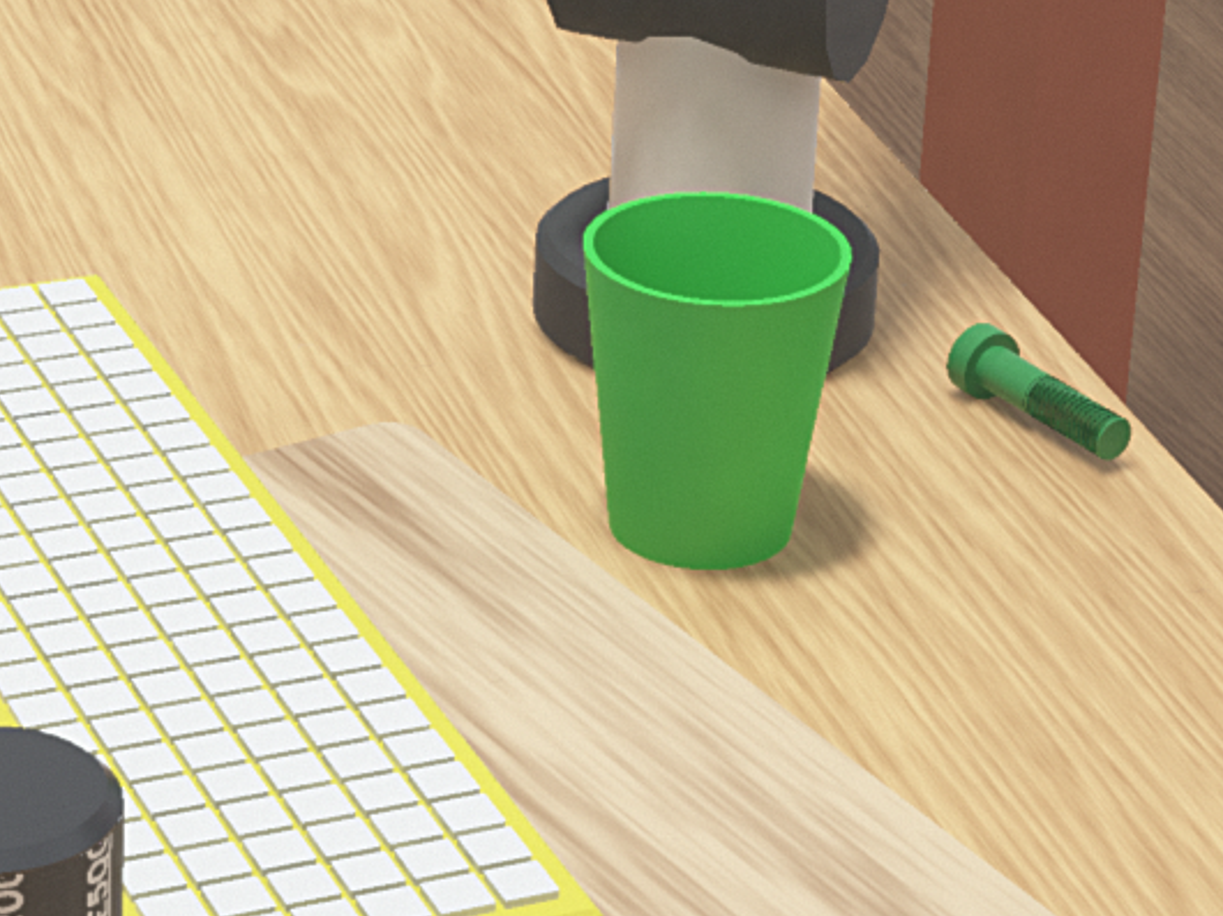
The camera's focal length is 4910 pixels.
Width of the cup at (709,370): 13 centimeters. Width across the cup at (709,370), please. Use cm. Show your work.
True span = 13.0 cm (as stated)
No estimate is needed, so the answer is 13.0 cm.
